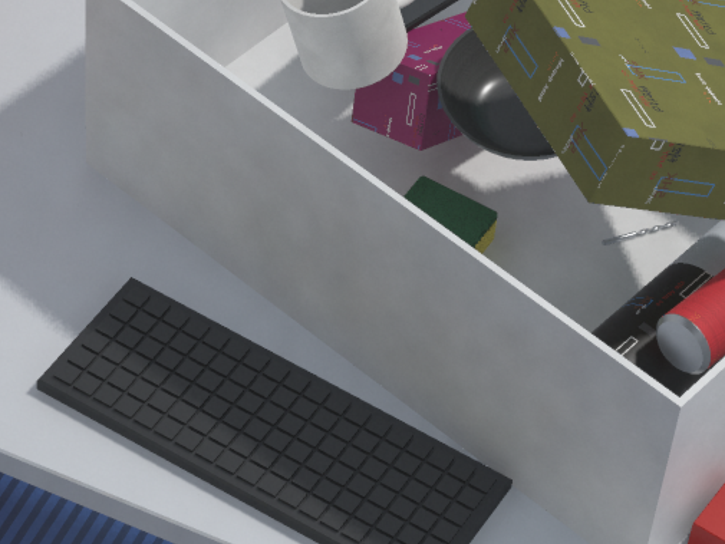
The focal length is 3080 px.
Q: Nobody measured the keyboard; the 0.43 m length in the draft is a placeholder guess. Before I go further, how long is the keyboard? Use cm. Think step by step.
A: Depth ≈ 240.2 cm
Endpoints: (84, 330), (470, 542)
Apparent size = √((470 − 84)² + (542 − 330)²) = 440 px
Physical size = depth × apparent size ÷ focal length = 240.2 × 440 ÷ 3080 = 34.3 cm
